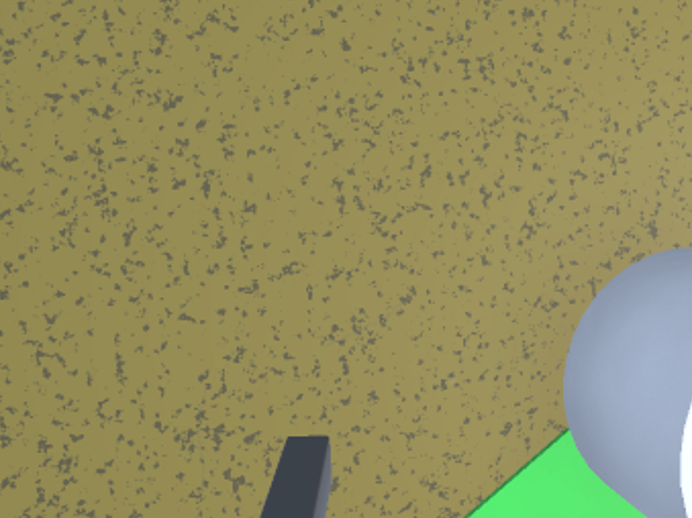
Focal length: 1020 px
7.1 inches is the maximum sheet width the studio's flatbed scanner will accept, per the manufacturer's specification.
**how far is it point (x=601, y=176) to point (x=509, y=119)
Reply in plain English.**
Approximately 1.5 inches.

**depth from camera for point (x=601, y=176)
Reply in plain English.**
12.9 inches, roughly.

